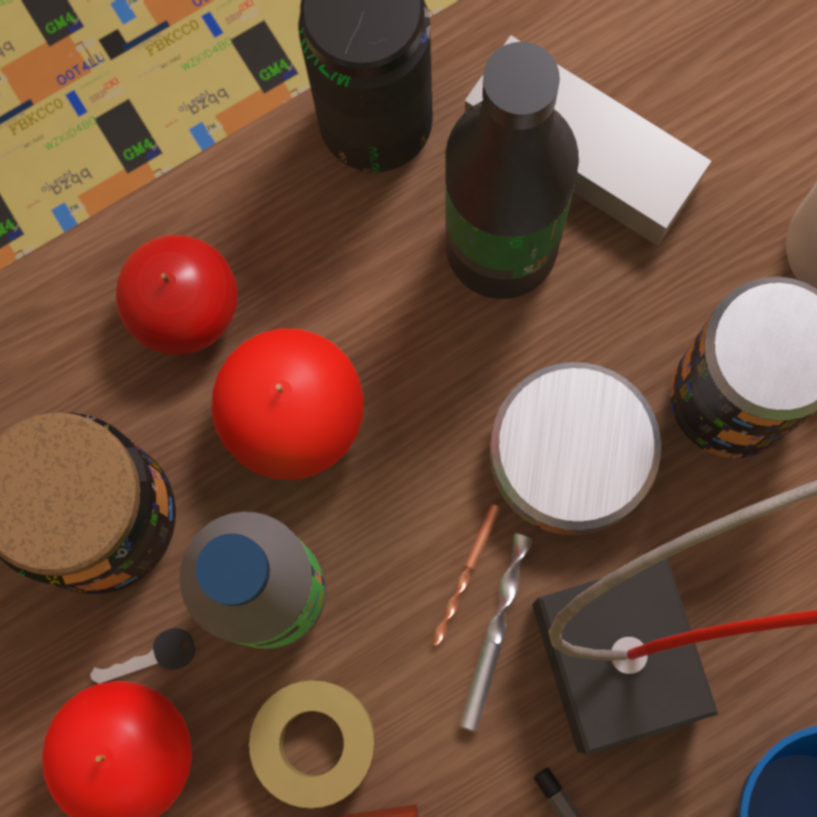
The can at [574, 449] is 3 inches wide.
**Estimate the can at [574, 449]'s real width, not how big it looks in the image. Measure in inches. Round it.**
3 inches

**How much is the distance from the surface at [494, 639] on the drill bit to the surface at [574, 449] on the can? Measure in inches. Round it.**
It comes to 4 inches.

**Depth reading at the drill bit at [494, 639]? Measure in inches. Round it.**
The camera is 28 inches from the drill bit at [494, 639].

